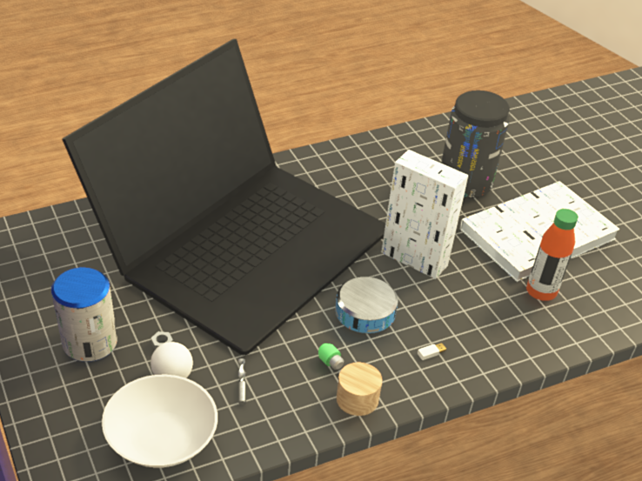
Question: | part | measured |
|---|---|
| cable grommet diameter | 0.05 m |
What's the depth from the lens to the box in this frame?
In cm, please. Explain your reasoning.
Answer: Real size ≈ 10.0 cm
Edges: (389, 207), (457, 222)
Size in the image = √((457 − 389)² + (222 − 207)²) = 70 px
Focal length ≈ 930 px
Depth = focal length × real size ÷ size in the image = 930 × 10.0 ÷ 70 = 132.9 cm
